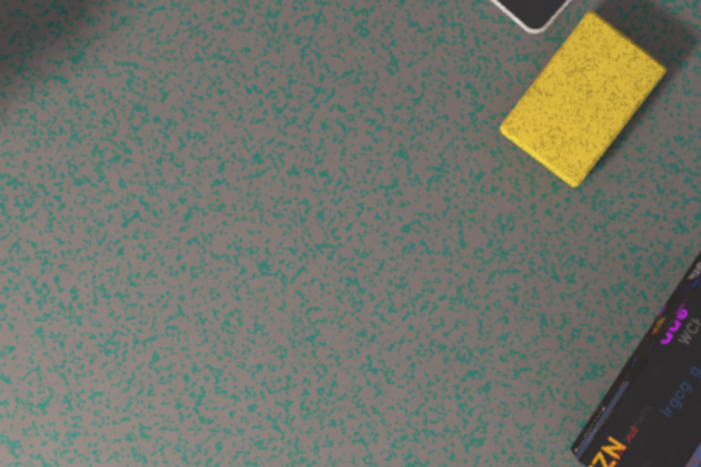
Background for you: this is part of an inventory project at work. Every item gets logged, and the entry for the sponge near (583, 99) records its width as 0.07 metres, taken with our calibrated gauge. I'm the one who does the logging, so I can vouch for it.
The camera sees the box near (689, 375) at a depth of 1.68 metres.
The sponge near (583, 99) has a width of 0.07 metres.
